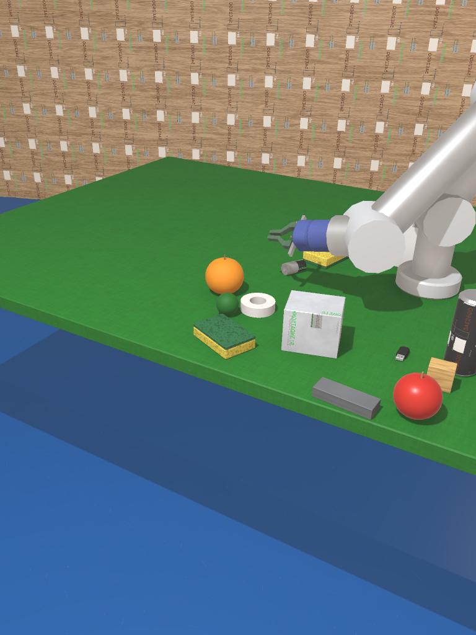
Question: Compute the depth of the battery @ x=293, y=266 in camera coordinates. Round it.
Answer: 48 in

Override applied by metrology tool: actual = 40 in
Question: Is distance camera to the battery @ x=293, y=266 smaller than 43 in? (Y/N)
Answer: Y

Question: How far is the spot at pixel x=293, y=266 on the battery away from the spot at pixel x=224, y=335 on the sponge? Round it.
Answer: 11 in

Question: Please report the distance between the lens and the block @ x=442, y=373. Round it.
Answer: 28 in

